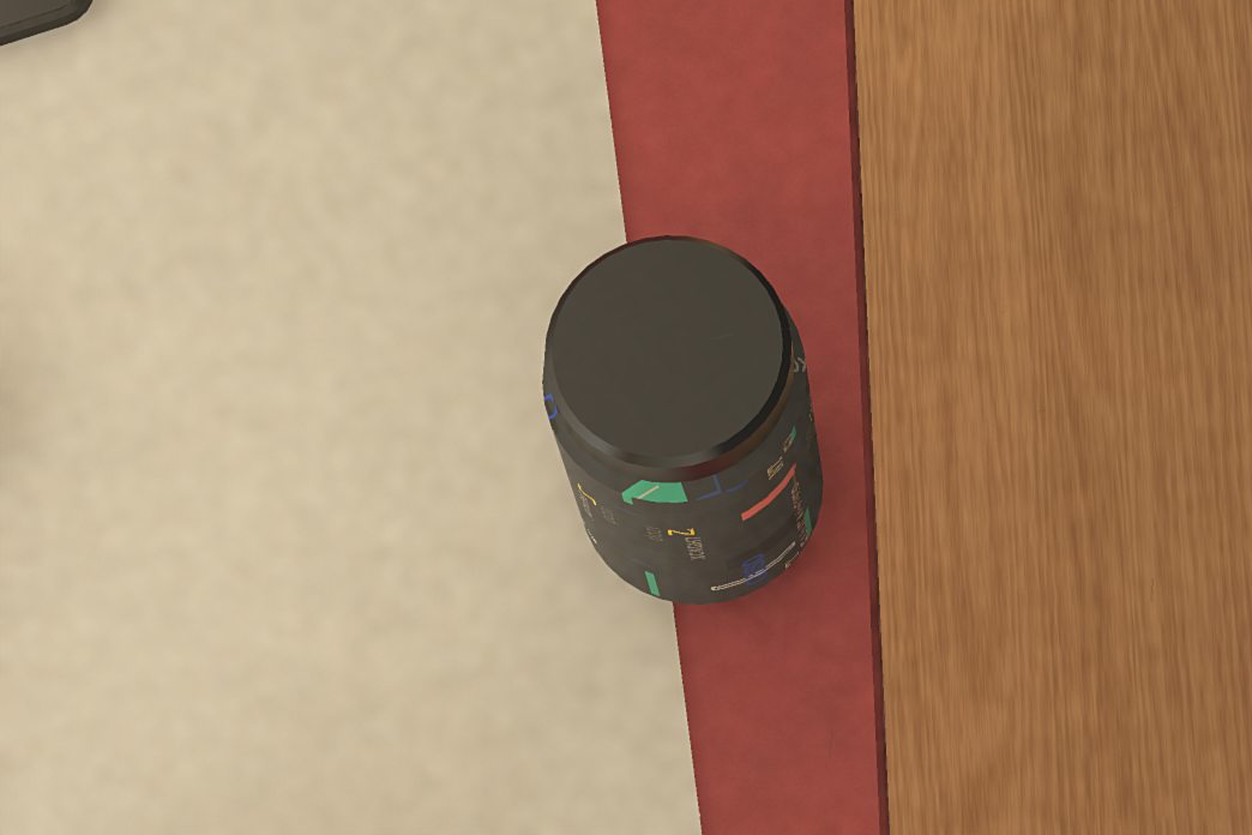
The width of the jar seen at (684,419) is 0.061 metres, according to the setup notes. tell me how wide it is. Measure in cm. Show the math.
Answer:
Physical span = 6.1 cm (as stated)
No estimate is needed, so the answer is 6.1 cm.
